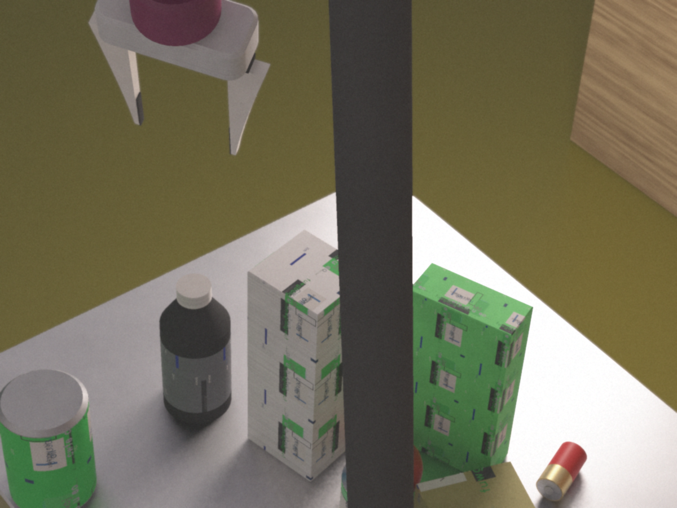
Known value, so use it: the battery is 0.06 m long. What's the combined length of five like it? 0.3 m
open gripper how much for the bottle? 0.06 m
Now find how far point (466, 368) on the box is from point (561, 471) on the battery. 0.15 m
